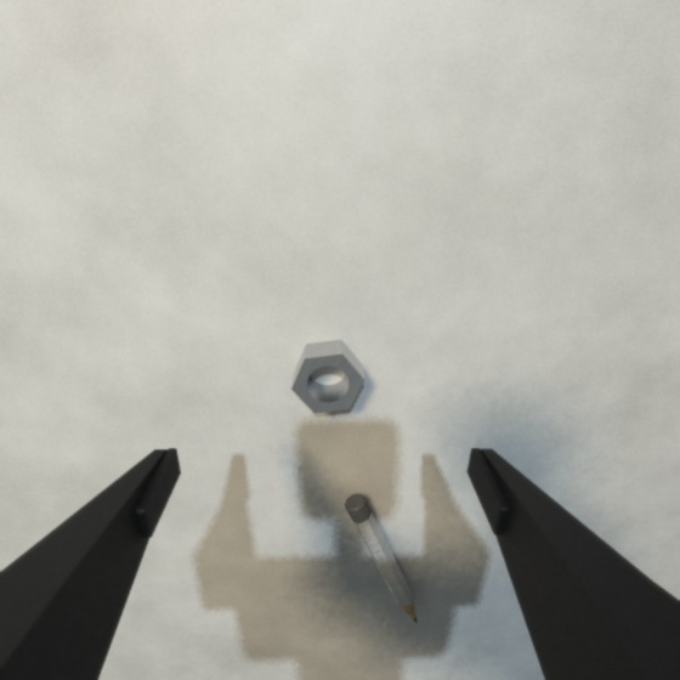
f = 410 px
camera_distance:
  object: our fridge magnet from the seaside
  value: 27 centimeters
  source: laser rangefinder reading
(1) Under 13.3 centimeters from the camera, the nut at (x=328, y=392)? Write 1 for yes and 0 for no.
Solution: 0
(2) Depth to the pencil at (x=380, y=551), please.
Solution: 21.1 centimeters.
